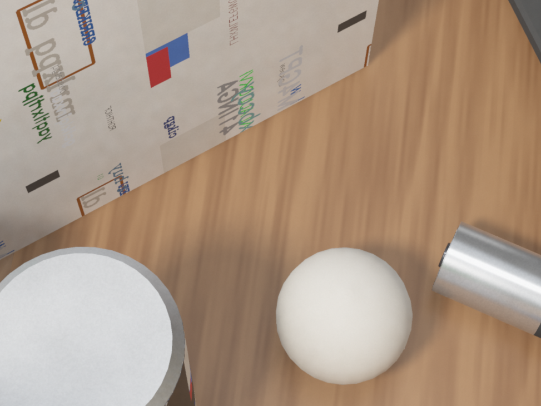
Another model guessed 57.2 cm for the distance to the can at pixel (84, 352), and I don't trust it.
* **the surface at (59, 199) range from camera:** 53.7 cm
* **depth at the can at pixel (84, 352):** 42.5 cm
